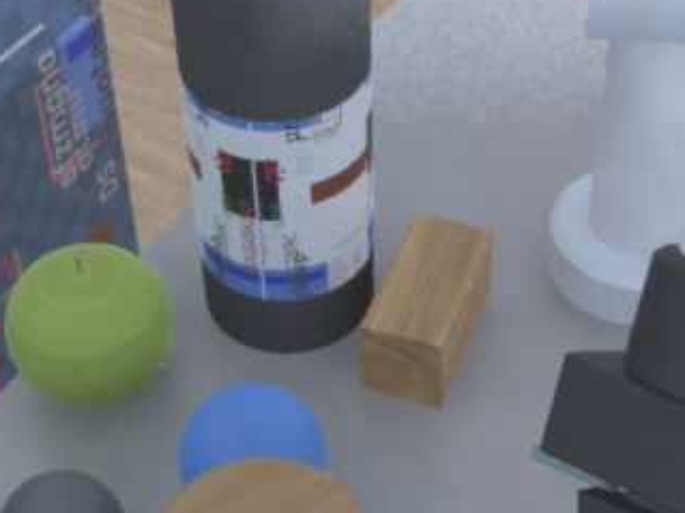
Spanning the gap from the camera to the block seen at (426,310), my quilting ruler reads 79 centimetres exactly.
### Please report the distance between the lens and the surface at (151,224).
205.9 centimetres

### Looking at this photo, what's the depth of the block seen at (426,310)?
79 centimetres

